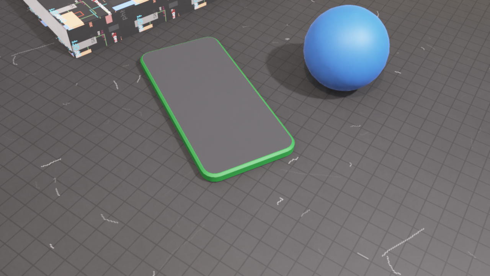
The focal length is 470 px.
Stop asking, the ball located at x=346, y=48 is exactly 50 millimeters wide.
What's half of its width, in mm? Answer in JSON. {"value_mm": 25}
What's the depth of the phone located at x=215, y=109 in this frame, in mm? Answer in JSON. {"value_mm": 280}
